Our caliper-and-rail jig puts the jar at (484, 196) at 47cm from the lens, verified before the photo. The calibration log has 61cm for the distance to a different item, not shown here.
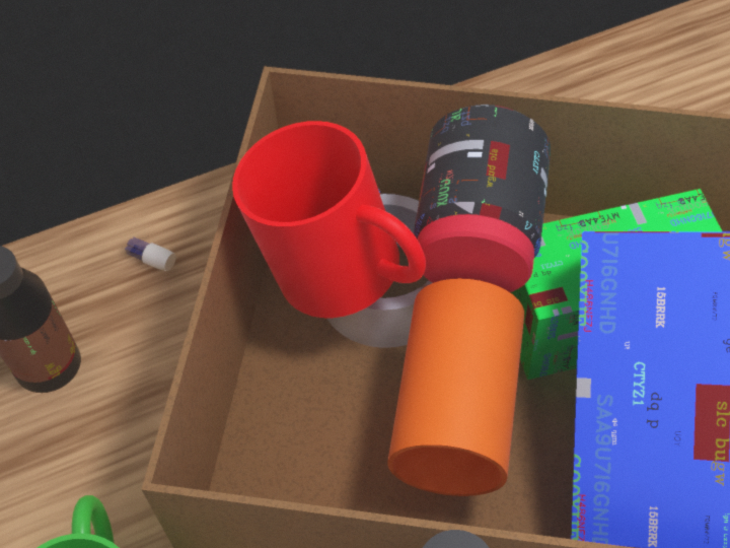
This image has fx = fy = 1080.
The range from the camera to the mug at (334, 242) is 47cm.
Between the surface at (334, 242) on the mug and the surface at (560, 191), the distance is 16.9cm.
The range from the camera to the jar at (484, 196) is 47cm.
